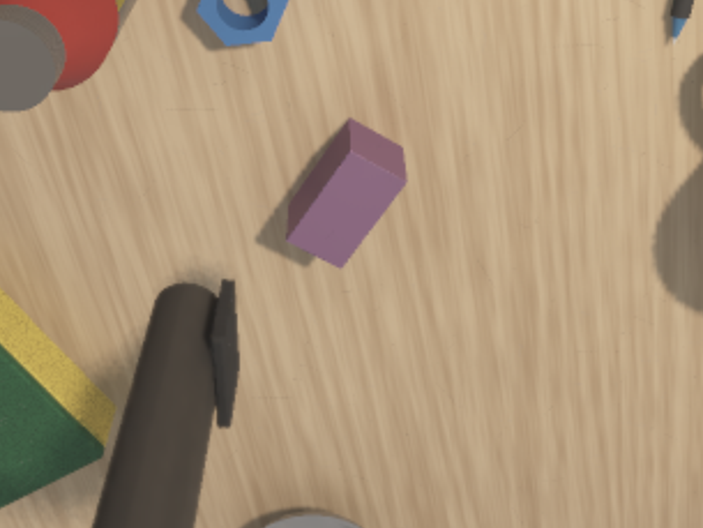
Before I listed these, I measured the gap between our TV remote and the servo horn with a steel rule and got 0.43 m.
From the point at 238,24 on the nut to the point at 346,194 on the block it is 0.084 m.
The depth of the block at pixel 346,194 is 0.413 m.
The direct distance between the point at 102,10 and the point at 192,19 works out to 0.091 m.
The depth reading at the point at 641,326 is 0.495 m.
